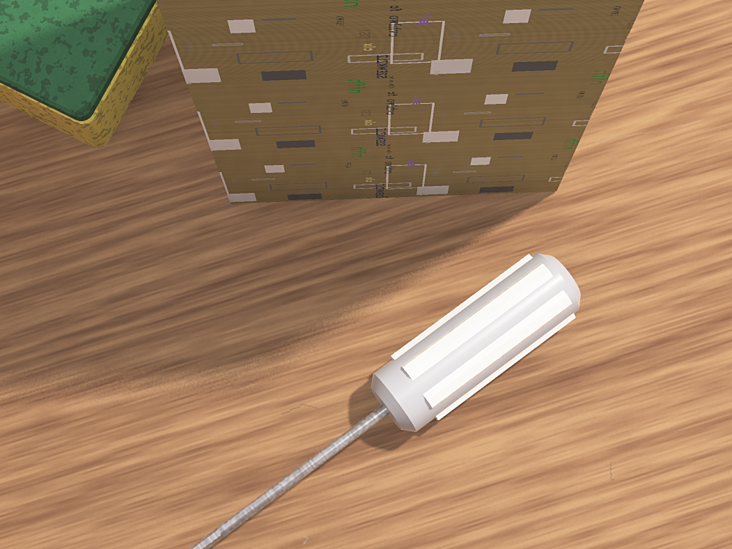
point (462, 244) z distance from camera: 0.478m
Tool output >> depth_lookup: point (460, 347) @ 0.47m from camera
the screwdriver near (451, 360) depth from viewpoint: 0.469m
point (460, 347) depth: 0.47m
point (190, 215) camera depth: 0.501m
